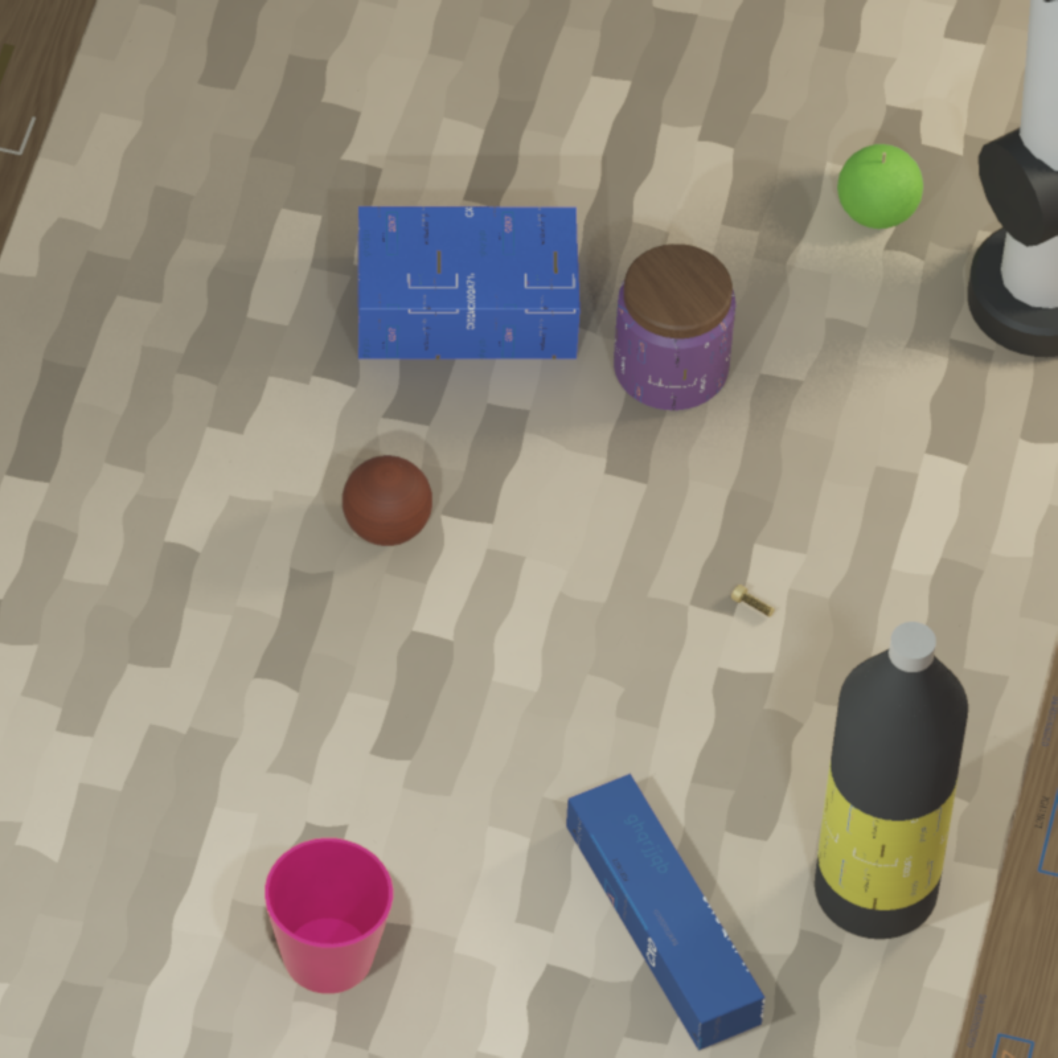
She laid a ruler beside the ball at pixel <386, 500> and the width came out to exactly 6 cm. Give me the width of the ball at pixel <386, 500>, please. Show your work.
True size = 6.0 cm (from the question)
There's nothing to calculate: the width is 6.0 cm.
